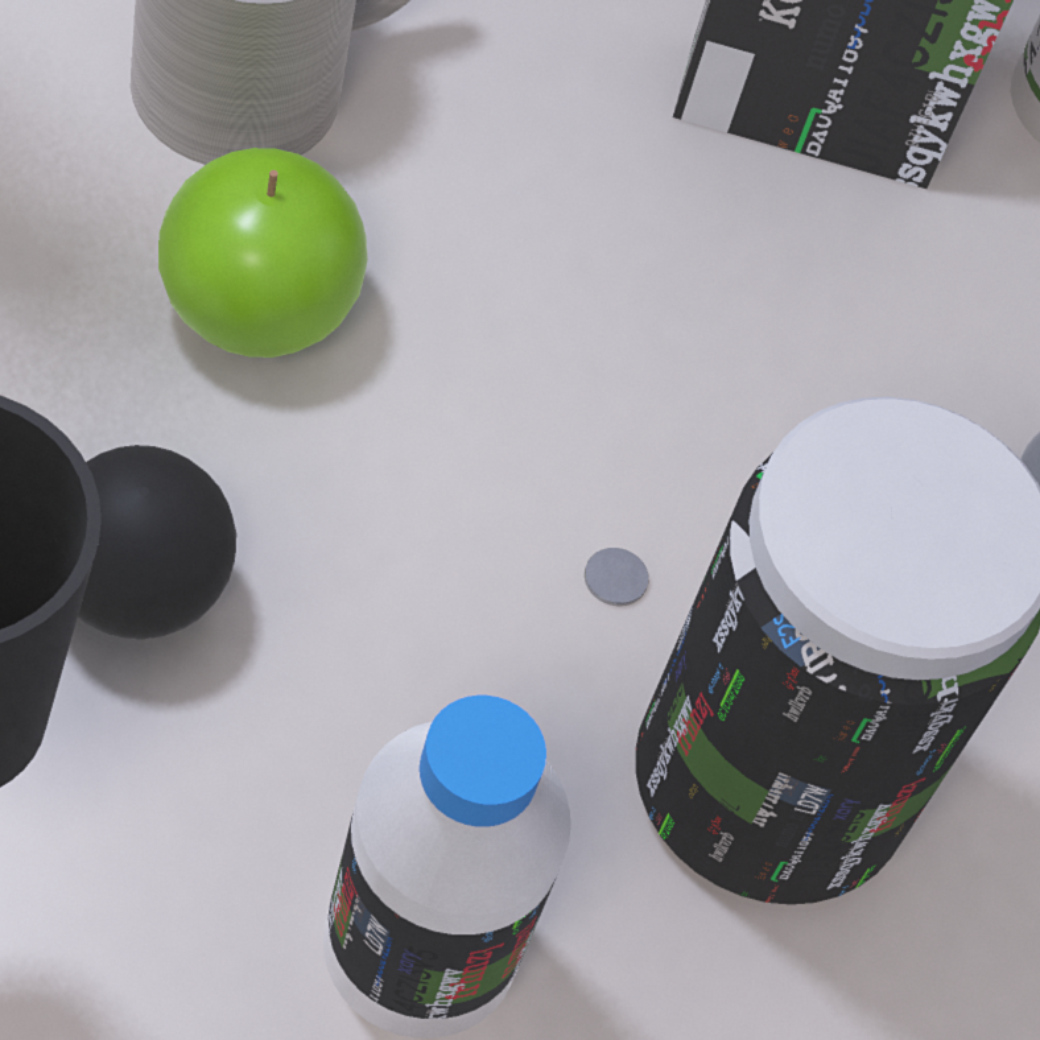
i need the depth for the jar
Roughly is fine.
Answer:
27 in
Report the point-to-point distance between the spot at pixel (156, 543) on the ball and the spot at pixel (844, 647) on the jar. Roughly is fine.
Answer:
8 in
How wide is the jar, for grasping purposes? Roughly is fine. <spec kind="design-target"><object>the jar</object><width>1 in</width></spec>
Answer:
3 in
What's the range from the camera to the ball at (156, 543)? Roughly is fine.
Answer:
31 in
